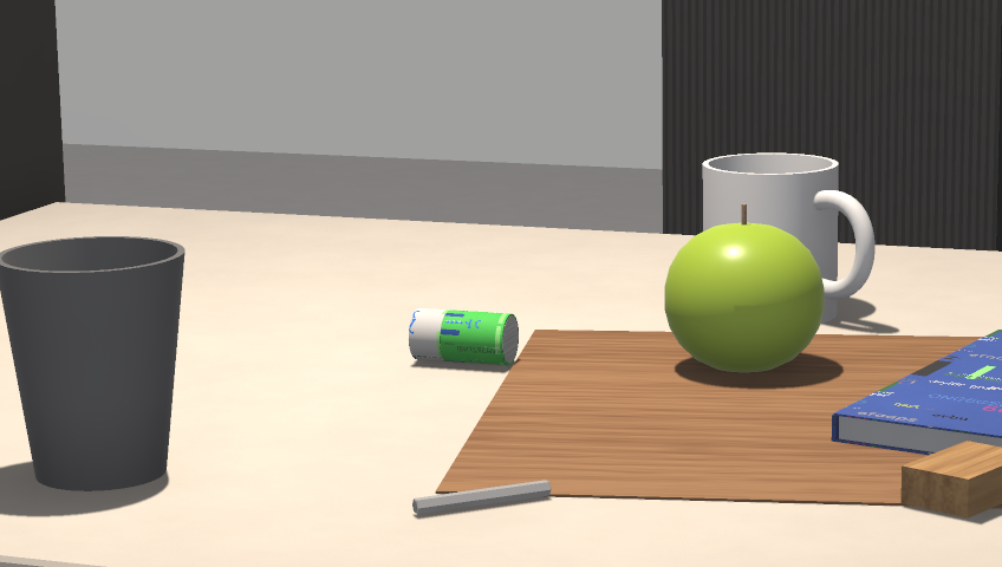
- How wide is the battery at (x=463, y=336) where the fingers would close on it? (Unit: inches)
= 1
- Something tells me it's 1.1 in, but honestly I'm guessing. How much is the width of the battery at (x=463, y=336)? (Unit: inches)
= 1
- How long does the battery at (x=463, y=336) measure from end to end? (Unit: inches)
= 2.2
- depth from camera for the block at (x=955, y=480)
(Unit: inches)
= 40.1
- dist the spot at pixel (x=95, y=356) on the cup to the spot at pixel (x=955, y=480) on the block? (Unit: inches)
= 13.9
